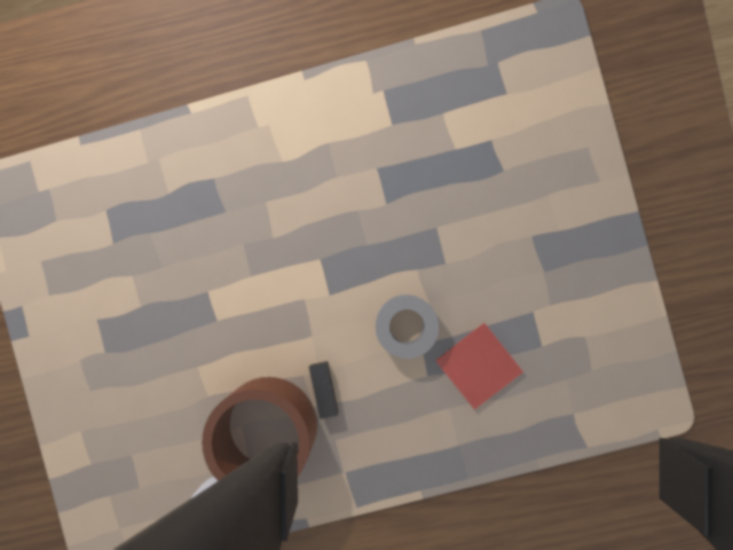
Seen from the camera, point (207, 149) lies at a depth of 445mm.
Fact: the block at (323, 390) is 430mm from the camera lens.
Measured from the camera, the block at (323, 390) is 430mm away.
